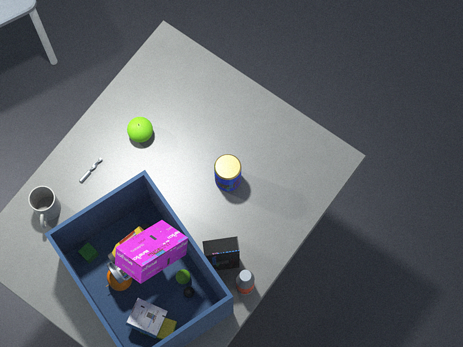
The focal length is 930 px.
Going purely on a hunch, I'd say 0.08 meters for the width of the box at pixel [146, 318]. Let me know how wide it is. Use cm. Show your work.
Distance ≈ 242.7 cm
Endpoints: (131, 311), (161, 324)
Size in the image = √((161 - 131)² + (324 - 311)²) = 33 px
Physical size = distance · size in the image / focal length = 242.7 · 33 / 930 = 8.6 cm
